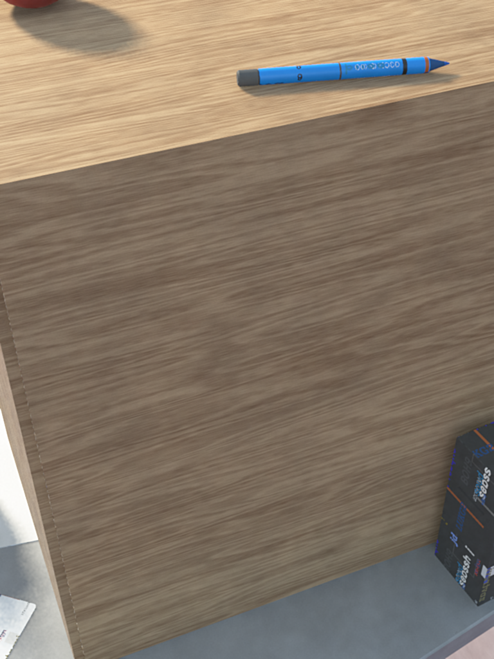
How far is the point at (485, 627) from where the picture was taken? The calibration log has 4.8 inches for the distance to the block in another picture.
33.8 inches

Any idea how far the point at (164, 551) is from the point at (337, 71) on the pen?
15.6 inches

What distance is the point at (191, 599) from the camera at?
31.8 inches

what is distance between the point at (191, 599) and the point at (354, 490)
6.6 inches

